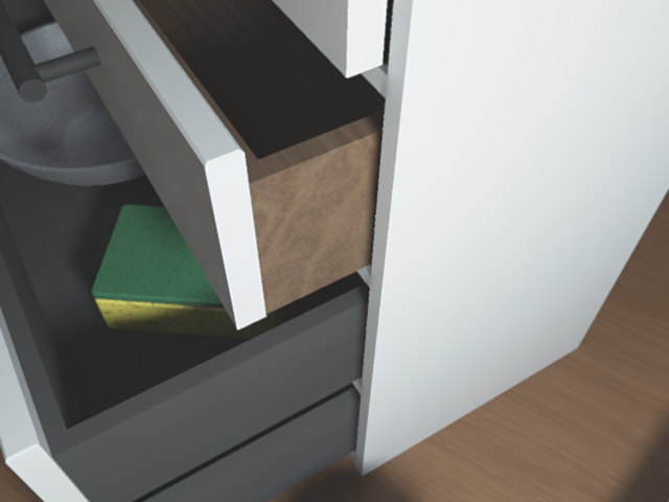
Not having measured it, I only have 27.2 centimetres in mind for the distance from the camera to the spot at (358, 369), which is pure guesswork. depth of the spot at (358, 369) 34.6 centimetres
